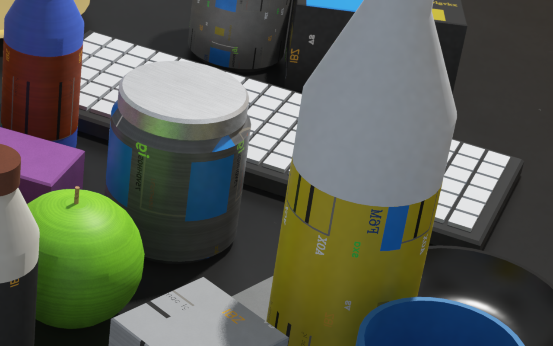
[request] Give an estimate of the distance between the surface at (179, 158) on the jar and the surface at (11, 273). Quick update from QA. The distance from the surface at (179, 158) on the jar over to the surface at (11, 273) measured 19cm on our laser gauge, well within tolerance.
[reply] It's 19cm.
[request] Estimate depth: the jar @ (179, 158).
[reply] That's 94.7cm.
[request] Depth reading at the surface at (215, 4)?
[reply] The camera is 124.5cm from the surface at (215, 4).
